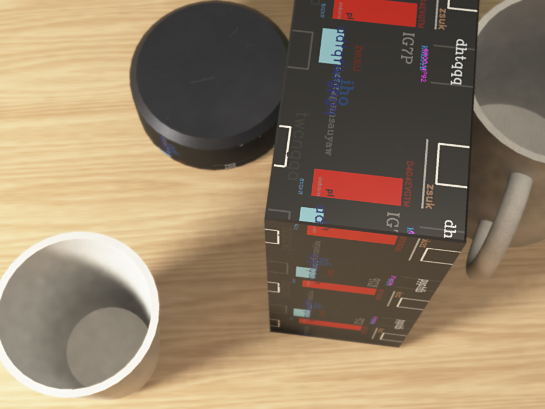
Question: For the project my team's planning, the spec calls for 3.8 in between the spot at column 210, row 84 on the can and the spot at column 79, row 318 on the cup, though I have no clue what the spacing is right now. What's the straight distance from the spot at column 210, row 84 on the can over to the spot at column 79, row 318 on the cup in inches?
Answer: Around 5.2 in

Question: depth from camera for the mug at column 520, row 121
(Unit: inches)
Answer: Around 18.6 in

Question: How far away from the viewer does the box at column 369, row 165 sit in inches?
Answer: Around 11.3 in

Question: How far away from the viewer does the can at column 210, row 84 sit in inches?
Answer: Around 17.6 in

